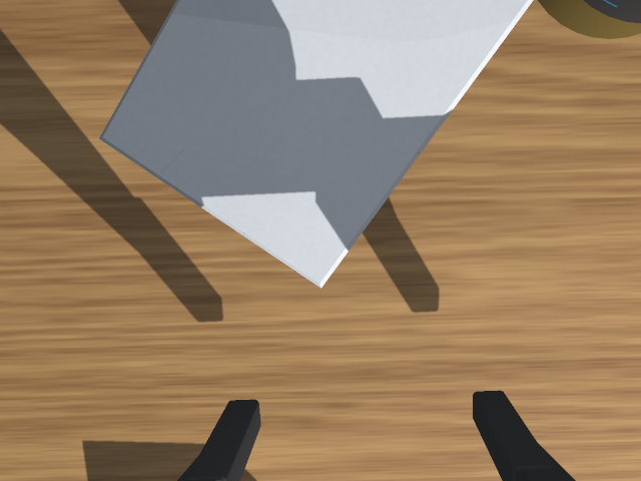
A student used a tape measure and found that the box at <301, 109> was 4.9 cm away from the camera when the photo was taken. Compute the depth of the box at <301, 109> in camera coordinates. 4.9 cm
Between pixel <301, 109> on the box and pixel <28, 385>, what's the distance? 11.8 cm
